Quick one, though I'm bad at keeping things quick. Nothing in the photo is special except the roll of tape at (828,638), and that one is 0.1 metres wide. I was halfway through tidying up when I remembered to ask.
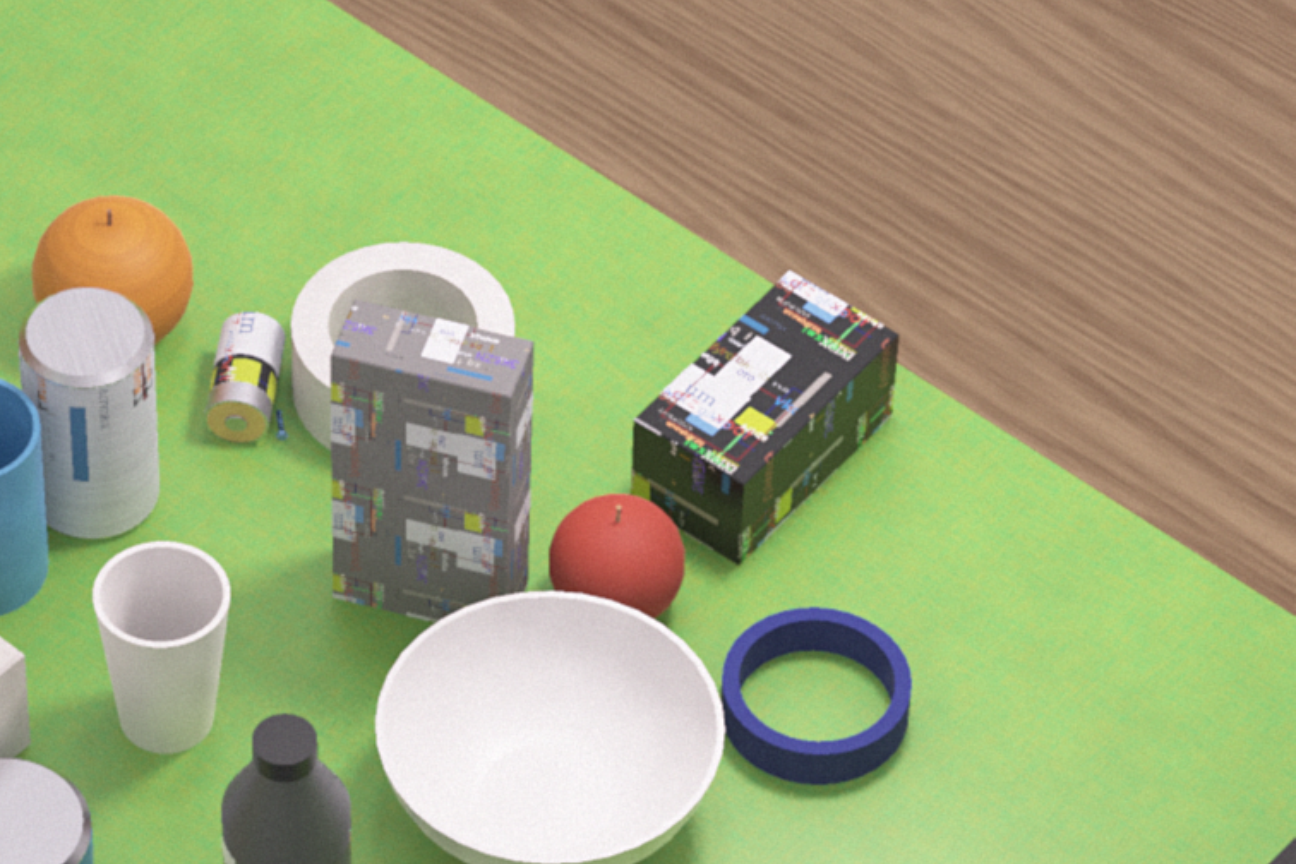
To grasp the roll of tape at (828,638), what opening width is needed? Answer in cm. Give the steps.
Real span ≈ 10.0 cm (given)
There's nothing to calculate: the width is 10.0 cm.
